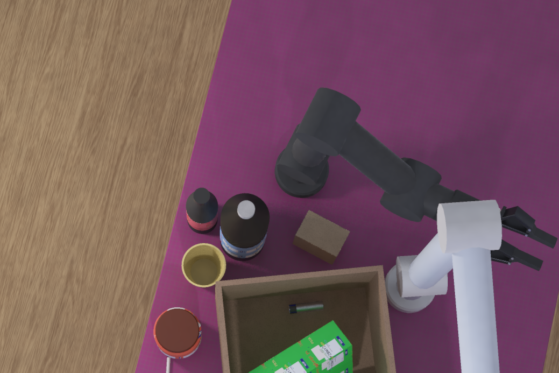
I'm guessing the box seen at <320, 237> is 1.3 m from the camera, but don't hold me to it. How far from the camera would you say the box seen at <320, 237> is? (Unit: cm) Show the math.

True size ≈ 8.6 cm
Edges: (300, 226), (340, 248)
Apparent size = √((340 − 300)² + (248 − 226)²) = 46 px
Focal length ≈ 1410 px
Depth = focal length × true size ÷ apparent size = 1410 × 8.6 ÷ 46 = 263.6 cm
